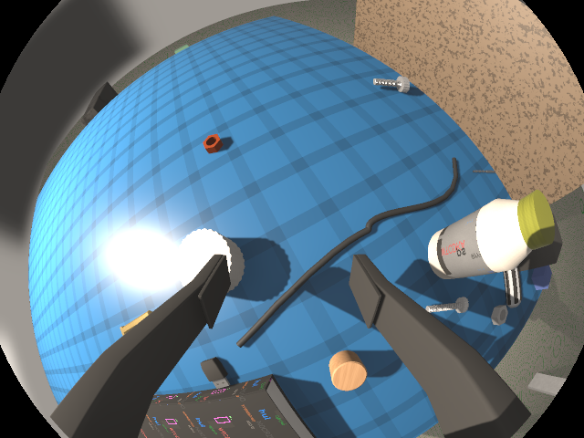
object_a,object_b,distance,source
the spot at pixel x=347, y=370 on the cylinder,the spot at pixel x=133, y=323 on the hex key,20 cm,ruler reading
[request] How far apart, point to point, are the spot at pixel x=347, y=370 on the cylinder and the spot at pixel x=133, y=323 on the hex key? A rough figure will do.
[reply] 20 cm
